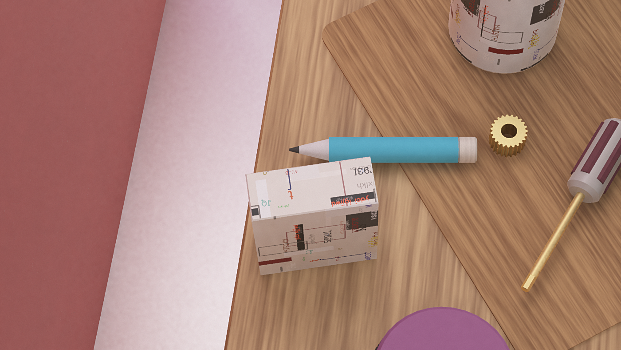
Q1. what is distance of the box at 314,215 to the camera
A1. 84 cm.

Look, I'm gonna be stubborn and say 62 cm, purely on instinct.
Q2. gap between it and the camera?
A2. 84 cm.

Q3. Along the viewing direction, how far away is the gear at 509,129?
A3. 94 cm.

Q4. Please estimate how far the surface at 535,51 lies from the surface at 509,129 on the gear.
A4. 5 cm.

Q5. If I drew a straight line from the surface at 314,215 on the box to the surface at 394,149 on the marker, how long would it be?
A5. 11 cm.

